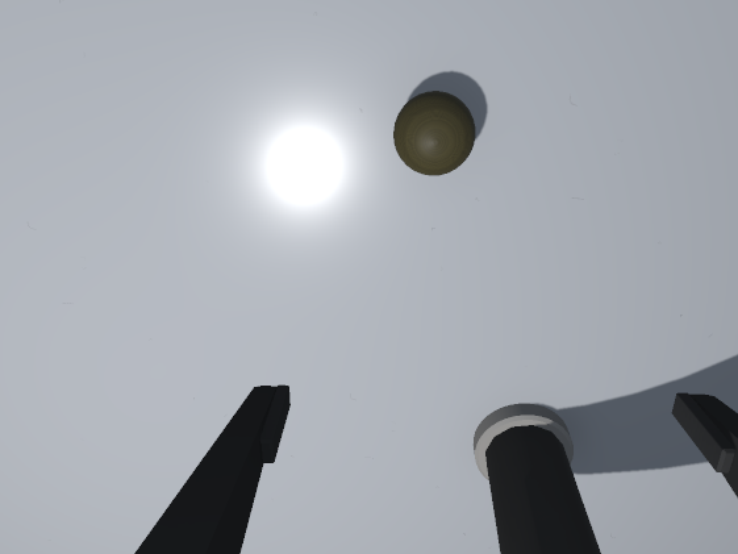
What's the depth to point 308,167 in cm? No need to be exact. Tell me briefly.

Around 45 cm.

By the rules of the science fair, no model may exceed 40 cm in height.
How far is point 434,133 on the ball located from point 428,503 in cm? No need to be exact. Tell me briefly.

Around 39 cm, point to point.

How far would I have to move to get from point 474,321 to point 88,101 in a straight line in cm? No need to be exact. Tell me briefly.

It comes to 35 cm.

